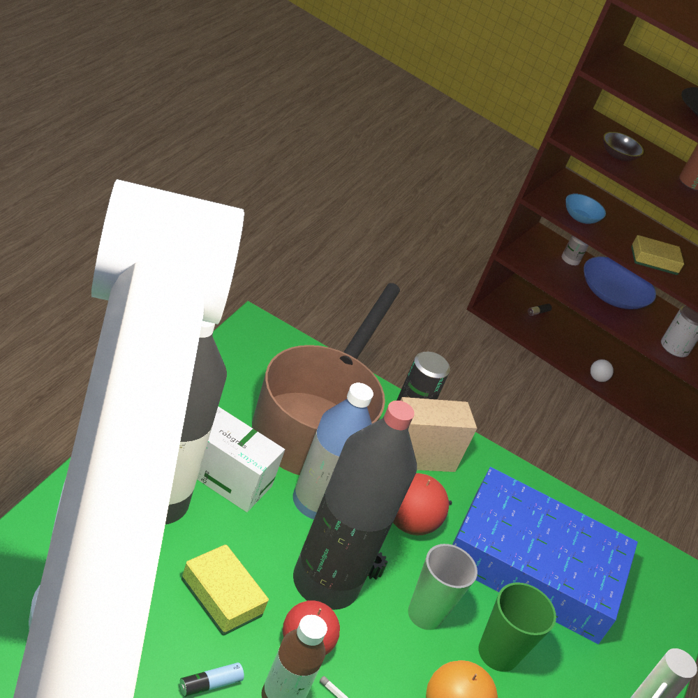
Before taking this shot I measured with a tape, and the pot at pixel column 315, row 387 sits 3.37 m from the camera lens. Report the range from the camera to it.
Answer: 3.37 m.
